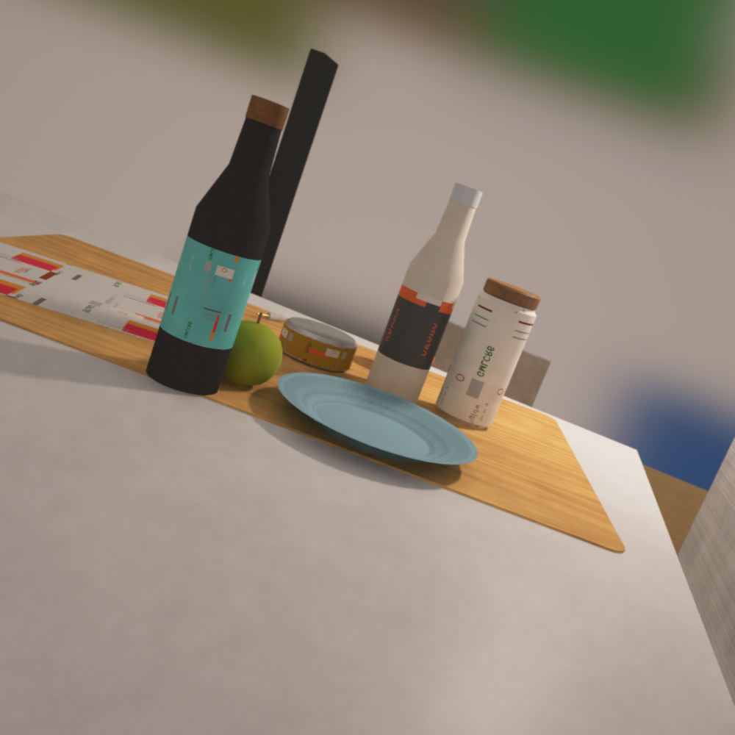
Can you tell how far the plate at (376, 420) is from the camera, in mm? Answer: 724 millimetres
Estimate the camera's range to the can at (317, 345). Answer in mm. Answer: 836 millimetres
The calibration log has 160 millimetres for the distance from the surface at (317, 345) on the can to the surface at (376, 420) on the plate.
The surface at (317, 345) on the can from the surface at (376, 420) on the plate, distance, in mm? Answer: 160 millimetres
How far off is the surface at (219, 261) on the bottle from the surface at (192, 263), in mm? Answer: 24 millimetres
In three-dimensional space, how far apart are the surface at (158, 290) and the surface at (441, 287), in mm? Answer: 380 millimetres
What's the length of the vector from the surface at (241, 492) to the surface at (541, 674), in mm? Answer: 222 millimetres
